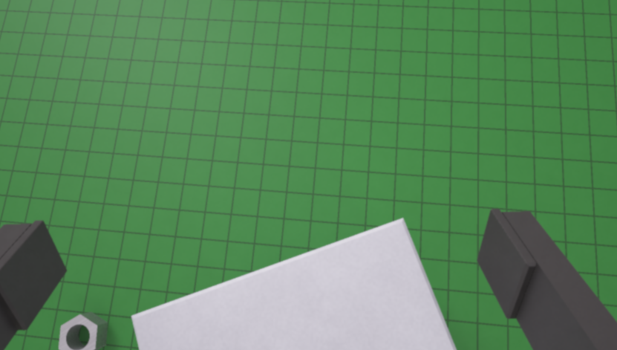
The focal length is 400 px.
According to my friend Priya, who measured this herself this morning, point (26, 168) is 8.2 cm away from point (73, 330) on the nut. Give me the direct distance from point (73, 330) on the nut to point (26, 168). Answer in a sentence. The distance from point (73, 330) on the nut to point (26, 168) is 8.2 cm.
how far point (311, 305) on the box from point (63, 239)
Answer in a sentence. The segment joining point (311, 305) on the box and point (63, 239) has a length of 14.8 cm.
